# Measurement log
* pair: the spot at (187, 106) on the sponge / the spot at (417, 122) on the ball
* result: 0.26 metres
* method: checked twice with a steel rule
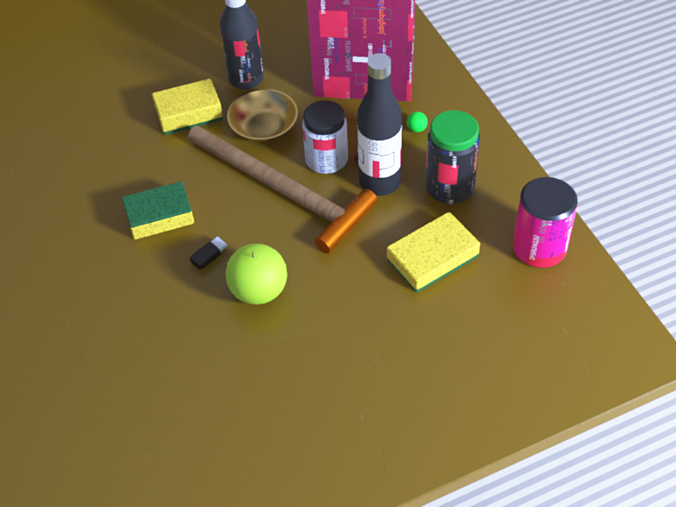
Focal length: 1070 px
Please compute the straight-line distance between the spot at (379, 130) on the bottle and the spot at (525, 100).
roughly 1.04 metres
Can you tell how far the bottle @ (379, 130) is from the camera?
roughly 1.08 metres
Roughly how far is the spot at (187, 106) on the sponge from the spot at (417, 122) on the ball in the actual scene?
0.26 metres
